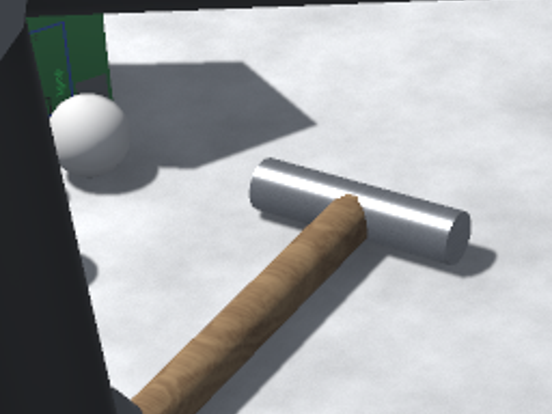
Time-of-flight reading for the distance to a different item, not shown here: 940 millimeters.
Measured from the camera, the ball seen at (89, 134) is 1195 millimeters away.
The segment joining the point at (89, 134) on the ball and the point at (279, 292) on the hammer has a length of 161 millimeters.
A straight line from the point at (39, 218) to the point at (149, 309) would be 430 millimeters long.
